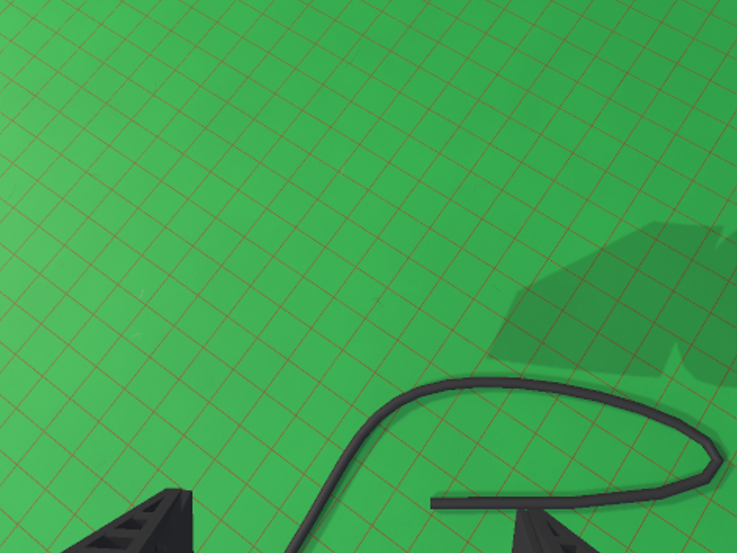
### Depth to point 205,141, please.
0.24 m.

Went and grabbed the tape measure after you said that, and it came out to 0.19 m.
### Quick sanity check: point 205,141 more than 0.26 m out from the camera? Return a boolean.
False

